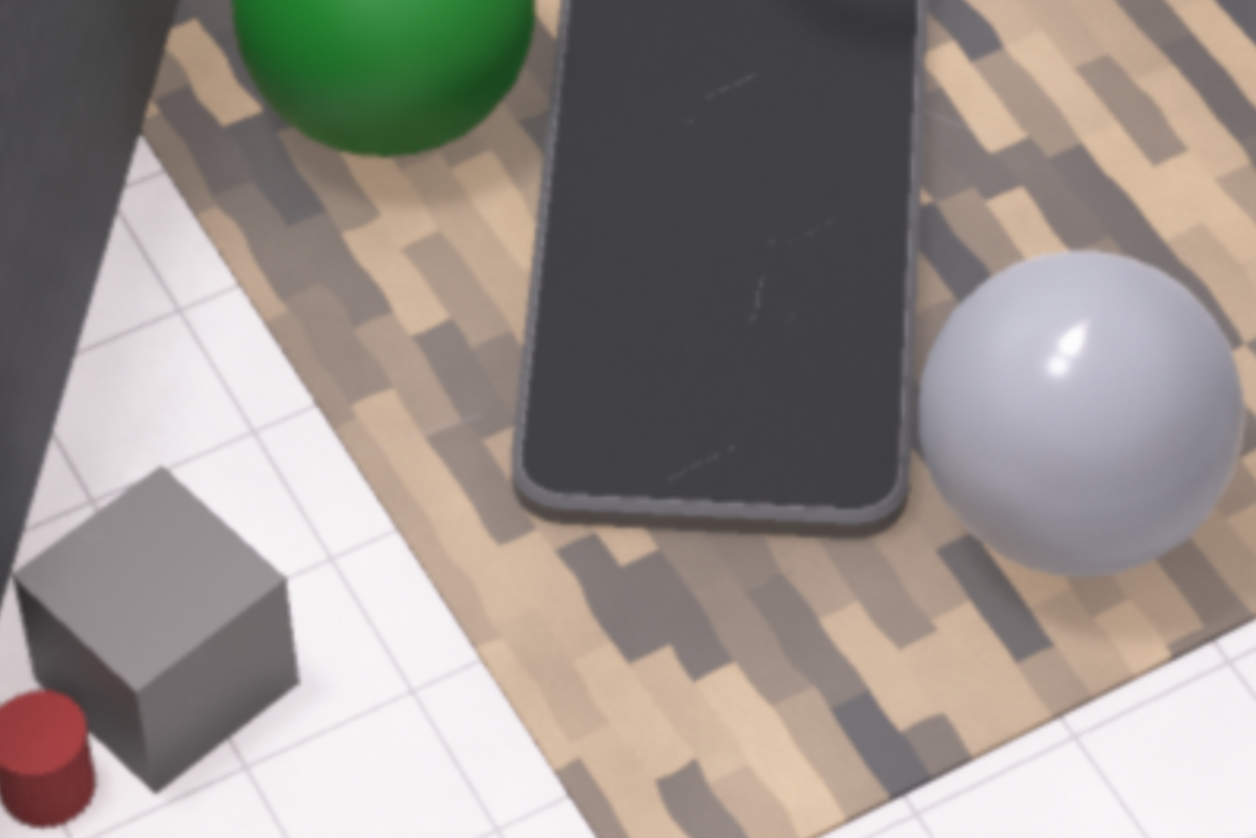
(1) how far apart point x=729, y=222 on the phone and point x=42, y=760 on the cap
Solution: About 6.6 inches
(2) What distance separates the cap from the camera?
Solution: About 28.6 inches
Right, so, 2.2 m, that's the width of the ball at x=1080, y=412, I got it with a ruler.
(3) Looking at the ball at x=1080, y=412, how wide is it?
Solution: About 2.2 inches, going by the photo. Is 2.2 m a typo?
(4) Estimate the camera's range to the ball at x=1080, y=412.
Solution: About 28.8 inches
